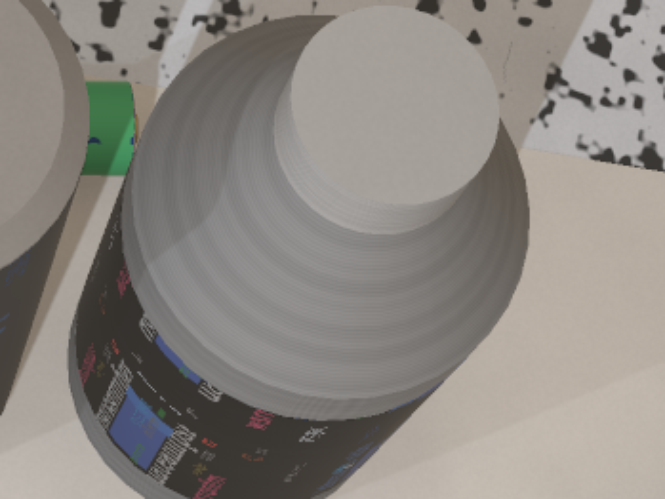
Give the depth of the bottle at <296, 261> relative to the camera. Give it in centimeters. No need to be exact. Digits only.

35

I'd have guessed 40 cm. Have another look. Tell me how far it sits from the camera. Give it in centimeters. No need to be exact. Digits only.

35

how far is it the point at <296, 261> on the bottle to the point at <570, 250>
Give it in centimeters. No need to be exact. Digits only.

15

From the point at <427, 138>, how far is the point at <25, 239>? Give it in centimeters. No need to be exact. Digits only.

6

